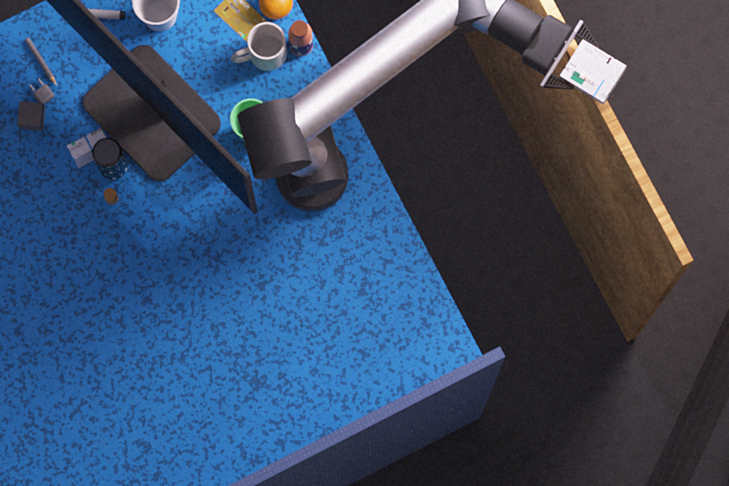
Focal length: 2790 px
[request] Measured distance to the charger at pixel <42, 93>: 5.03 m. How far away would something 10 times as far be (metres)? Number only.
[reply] 50.3
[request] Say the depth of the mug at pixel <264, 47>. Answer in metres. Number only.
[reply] 5.05
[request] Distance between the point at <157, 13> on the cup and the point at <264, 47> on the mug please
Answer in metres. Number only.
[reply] 0.2
